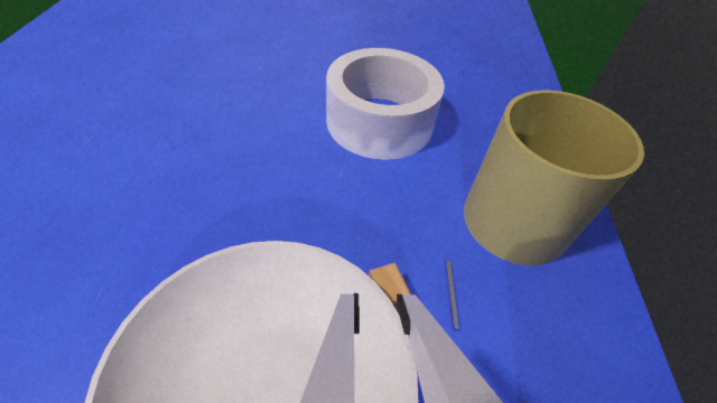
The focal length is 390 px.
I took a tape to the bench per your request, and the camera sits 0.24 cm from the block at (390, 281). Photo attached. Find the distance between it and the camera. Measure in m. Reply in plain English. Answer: I think there's been a mix-up: it looks like 0.242 m, not 0.24 cm.
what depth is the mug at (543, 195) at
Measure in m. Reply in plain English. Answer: Depth: 0.231 m.
